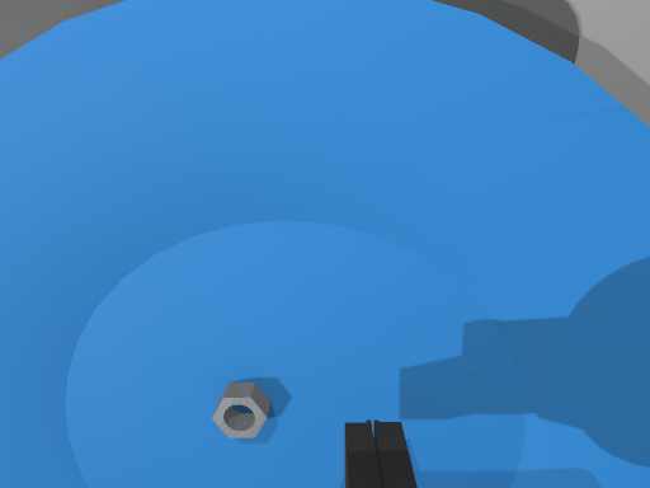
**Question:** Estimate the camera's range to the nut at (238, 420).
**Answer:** around 0.118 m

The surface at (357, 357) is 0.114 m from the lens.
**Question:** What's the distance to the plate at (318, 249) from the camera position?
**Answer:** around 0.105 m

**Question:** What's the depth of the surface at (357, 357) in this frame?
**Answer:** 0.114 m

